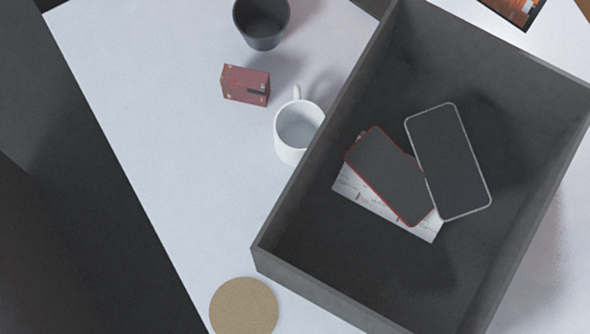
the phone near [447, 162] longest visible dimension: 0.16 metres
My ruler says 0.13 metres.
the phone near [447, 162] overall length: 0.13 metres
